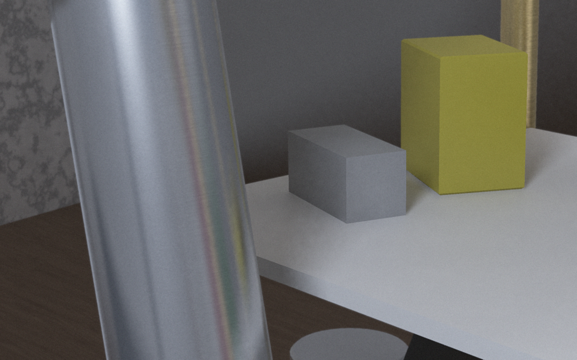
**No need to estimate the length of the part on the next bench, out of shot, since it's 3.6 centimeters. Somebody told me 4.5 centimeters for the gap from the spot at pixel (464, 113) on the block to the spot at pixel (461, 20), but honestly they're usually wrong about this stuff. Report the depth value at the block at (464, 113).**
57.3 centimeters.

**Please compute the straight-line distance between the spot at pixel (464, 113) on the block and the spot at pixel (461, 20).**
340.2 centimeters.

